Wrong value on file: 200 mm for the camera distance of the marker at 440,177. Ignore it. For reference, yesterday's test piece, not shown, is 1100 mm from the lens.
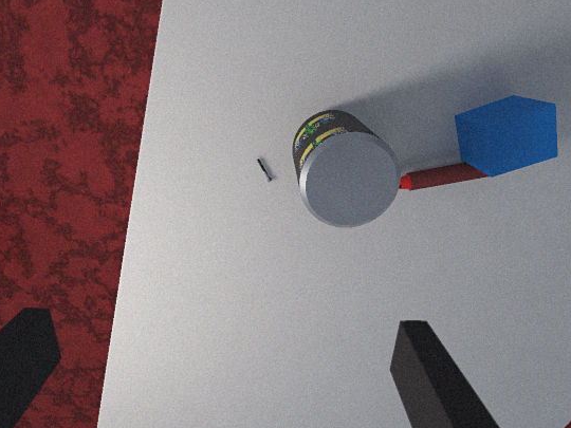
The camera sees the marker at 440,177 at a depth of 386 mm.
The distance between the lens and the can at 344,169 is 282 mm.
